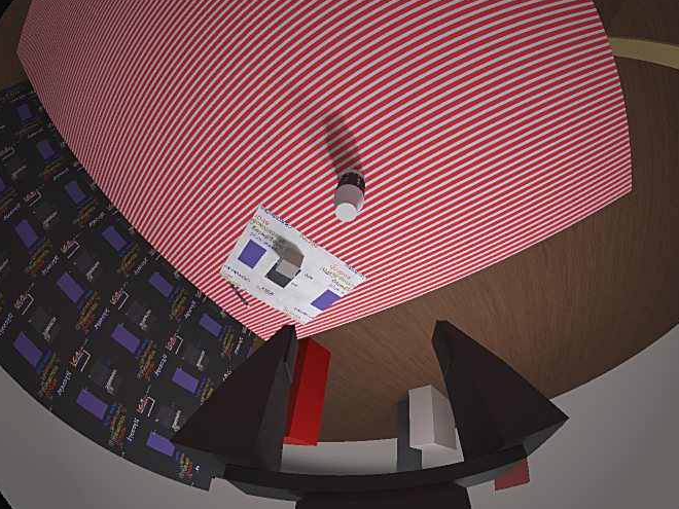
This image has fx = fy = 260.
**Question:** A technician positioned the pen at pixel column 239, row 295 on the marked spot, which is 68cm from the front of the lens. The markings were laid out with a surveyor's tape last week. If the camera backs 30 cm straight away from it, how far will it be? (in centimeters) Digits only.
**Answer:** 98

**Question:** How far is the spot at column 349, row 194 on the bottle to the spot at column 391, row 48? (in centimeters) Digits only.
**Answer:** 23.7

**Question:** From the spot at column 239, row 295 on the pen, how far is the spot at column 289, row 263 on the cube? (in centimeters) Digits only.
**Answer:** 24.6

